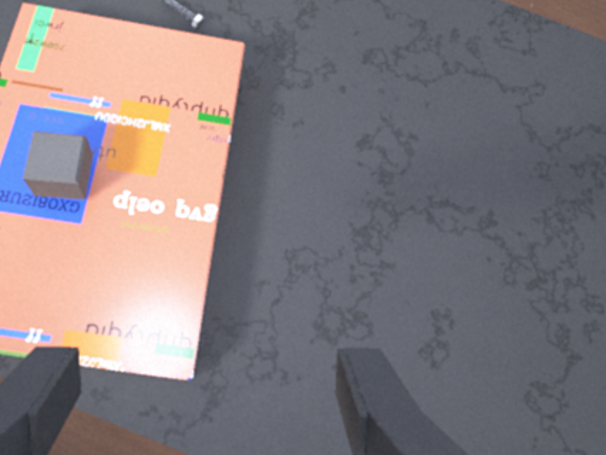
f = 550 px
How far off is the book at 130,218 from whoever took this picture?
0.26 metres

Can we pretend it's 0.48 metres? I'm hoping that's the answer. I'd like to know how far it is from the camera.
0.26 metres

